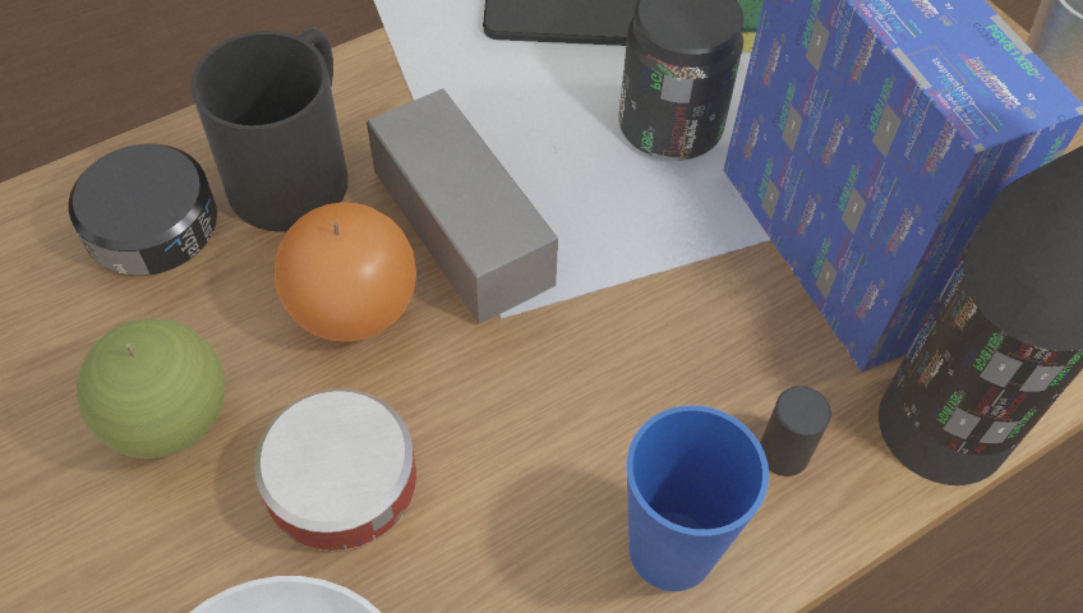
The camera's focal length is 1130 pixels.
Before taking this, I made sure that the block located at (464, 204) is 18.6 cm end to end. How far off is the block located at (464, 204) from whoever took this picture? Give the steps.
Physical size ≈ 18.6 cm (from the question)
Endpoints: (399, 107), (530, 298)
Size in pixels = √((530 − 399)² + (298 − 107)²) = 232 px
Distance from the camera = focal length × physical size ÷ size in pixels = 1130 × 18.6 ÷ 232 = 90.6 cm
